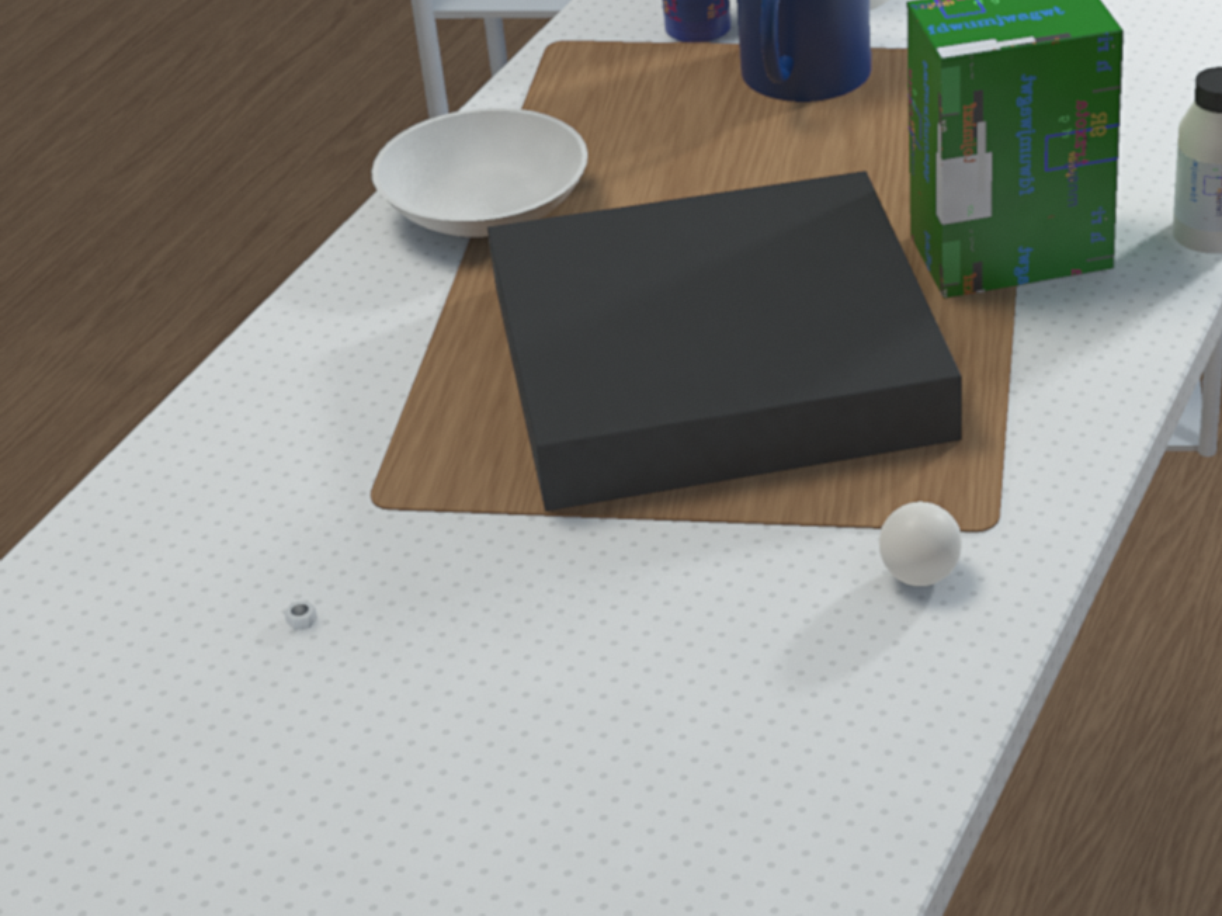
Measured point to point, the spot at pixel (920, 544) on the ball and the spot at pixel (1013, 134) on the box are 0.27 m apart.
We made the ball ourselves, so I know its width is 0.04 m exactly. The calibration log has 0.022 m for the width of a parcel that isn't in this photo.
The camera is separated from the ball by 1.206 m.
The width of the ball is 0.04 m.
